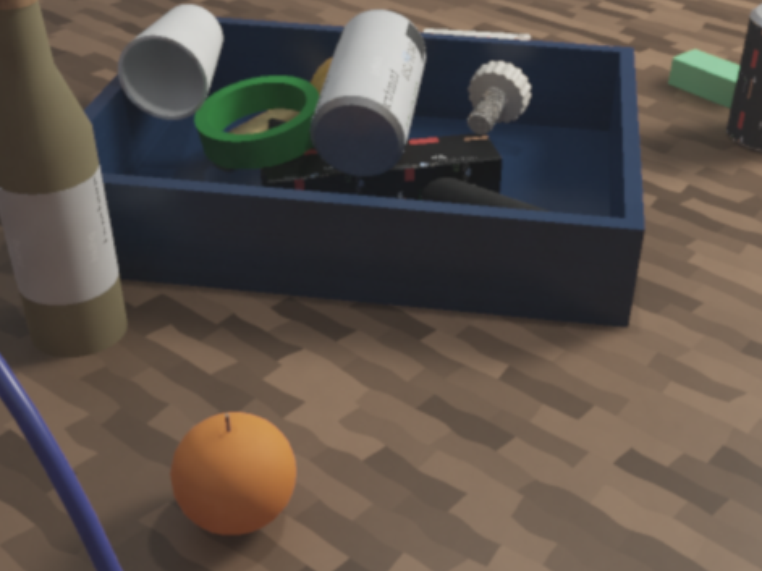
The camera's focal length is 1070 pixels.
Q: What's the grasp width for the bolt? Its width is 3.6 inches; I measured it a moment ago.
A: You said it's 3.6 inches.
